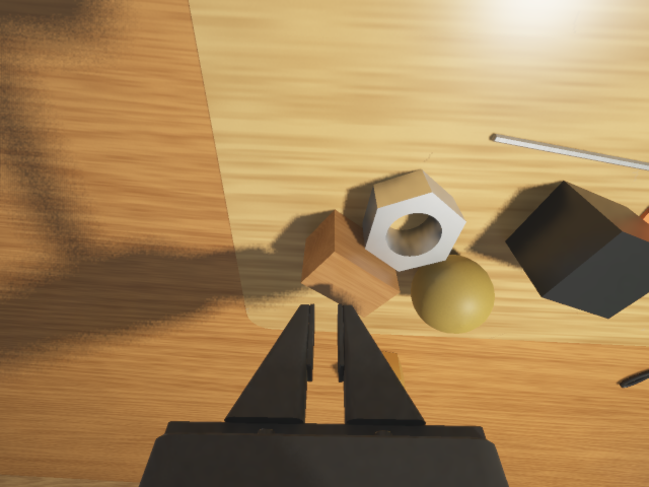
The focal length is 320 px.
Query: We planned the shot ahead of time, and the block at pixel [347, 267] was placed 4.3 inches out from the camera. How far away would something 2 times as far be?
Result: 8.6 inches.
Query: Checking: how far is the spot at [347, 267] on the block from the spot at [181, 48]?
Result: 3.3 inches.
